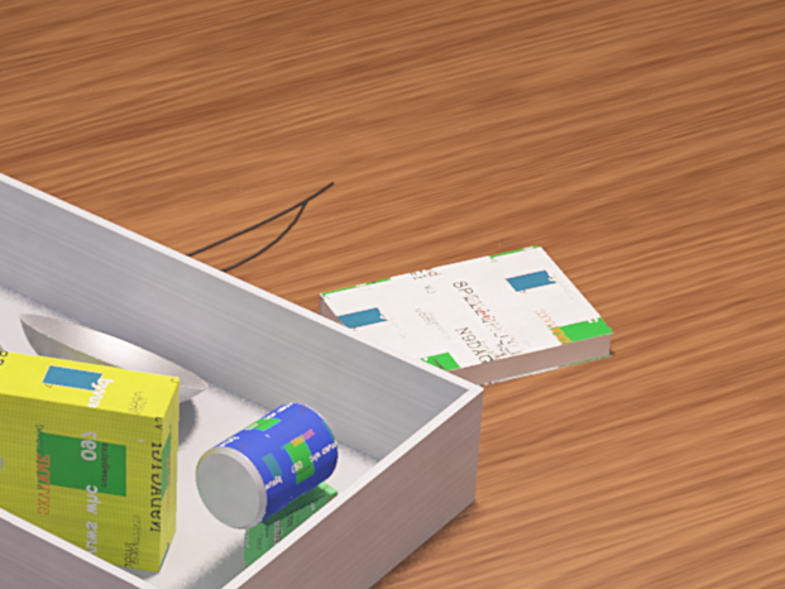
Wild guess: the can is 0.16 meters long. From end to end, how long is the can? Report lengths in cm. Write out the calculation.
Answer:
Distance from the camera: about 317.6 cm
Opposite edges: (203, 504), (330, 427)
Apparent size = sqrt((330 - 203)^2 + (504 - 427)^2) = 149 px
Focal length: about 3800 px
True size = distance from the camera * apparent size / focal length = 317.6 * 149 / 3800 = 12.5 cm
